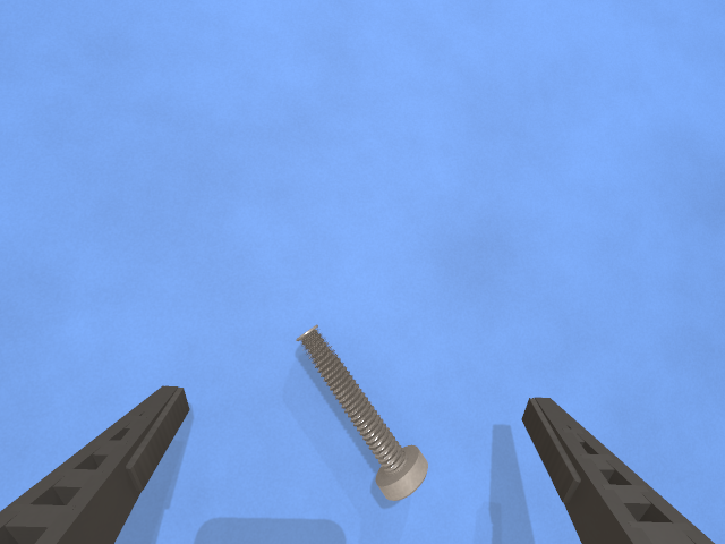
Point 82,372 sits 0.1 meters from the camera.
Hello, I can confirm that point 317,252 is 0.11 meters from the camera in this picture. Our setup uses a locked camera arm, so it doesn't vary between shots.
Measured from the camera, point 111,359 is 0.1 meters away.
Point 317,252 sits 0.11 meters from the camera.
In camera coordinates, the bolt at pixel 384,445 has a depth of 0.09 meters.
